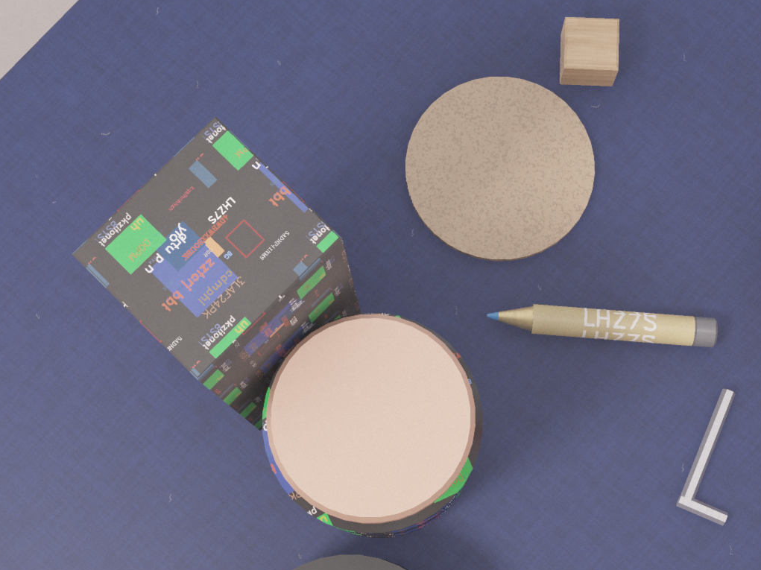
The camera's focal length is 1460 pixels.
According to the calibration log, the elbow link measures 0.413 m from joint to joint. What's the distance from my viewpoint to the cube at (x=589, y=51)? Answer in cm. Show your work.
True size ≈ 2.8 cm
Edges: (561, 51), (618, 52)
Apparent size = √((618 - 561)² + (52 - 51)²) = 57 px
Depth = focal length · true size / apparent size = 1460 · 2.8 / 57 = 71.7 cm
